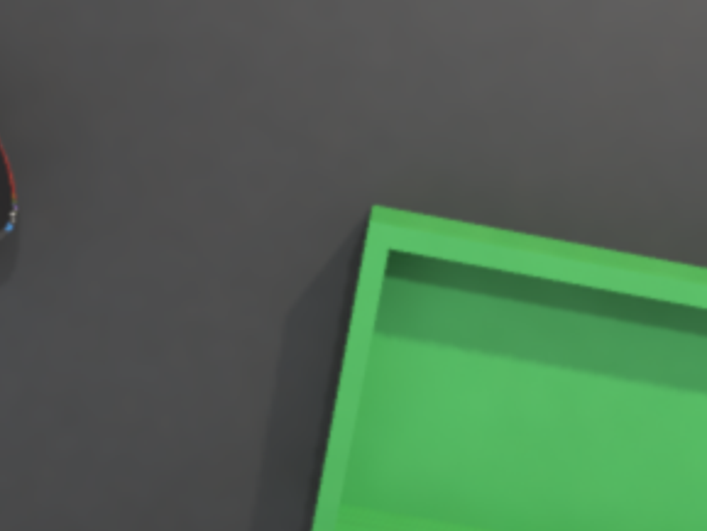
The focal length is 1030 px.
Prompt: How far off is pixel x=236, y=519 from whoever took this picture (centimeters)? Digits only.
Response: 23.5

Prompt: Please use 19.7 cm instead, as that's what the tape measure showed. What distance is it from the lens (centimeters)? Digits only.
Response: 19.7

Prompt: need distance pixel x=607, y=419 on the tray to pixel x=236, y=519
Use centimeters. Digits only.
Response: 7.3

